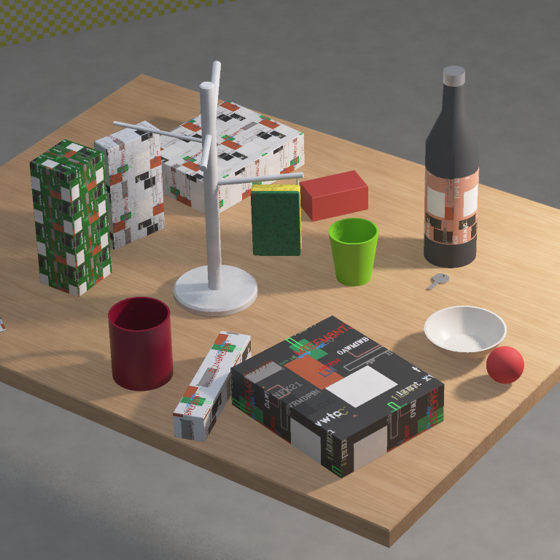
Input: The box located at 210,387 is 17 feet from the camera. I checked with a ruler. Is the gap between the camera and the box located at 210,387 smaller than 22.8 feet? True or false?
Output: true
